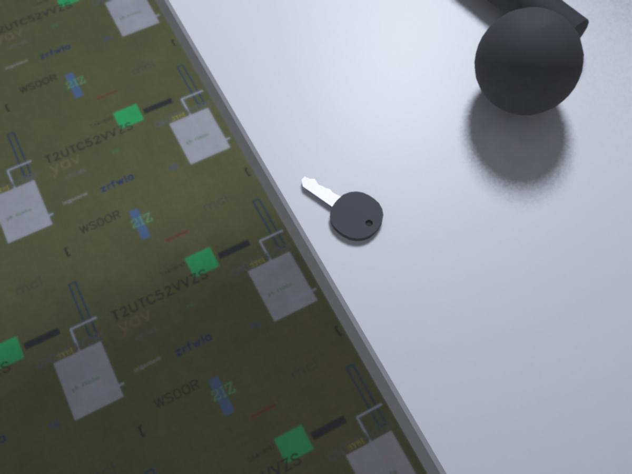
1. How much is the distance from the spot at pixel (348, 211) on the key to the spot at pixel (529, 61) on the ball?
About 11.8 centimetres.
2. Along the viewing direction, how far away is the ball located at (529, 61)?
About 36 centimetres.
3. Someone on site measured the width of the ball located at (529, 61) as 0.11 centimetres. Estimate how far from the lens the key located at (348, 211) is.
About 37.4 centimetres.
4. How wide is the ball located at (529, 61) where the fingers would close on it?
About 5.5 centimetres, going by the photo. Is 0.11 centimetres a typo?
